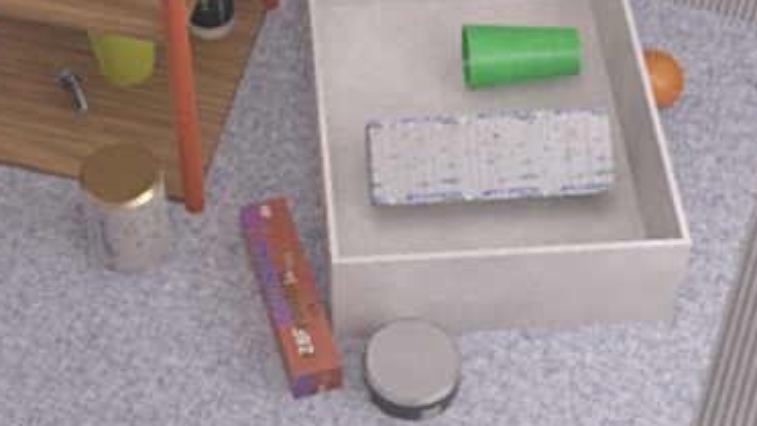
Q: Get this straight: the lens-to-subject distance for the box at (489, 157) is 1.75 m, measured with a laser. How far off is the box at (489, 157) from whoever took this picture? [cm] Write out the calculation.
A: Depth: about 175.0 cm (given)
Answer: 175.0 cm
